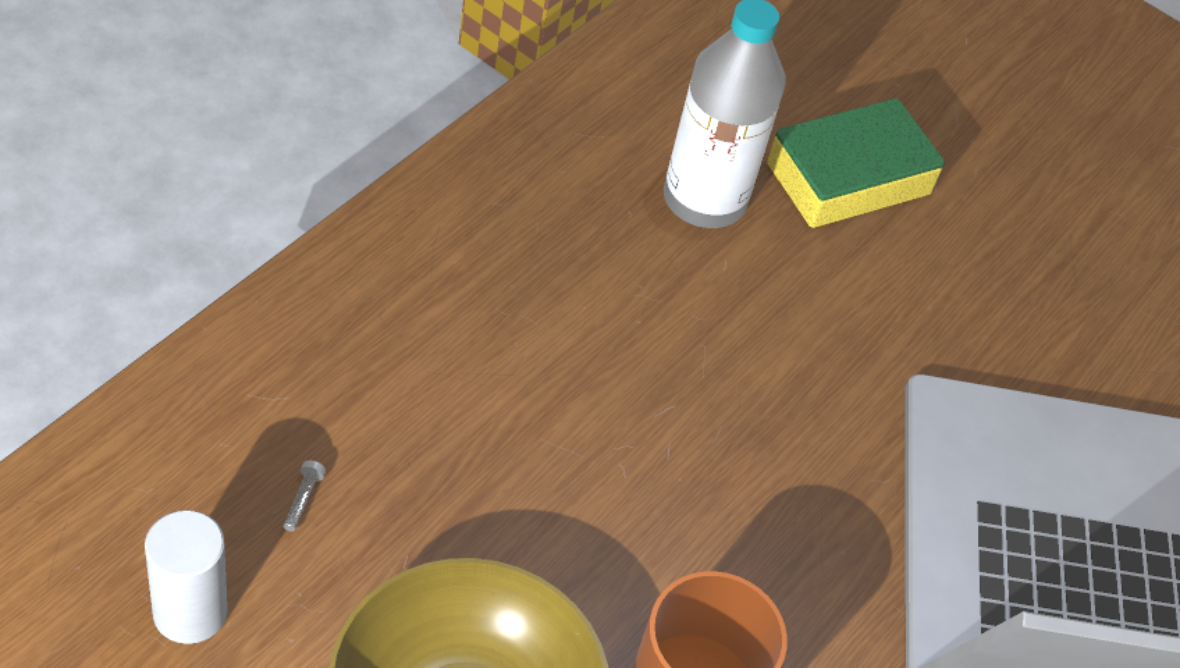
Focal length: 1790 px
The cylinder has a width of 42 mm.
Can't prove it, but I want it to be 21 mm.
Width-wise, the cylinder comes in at 42 mm.
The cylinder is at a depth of 1000 mm.
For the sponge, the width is 79 mm.
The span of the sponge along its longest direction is 118 mm.
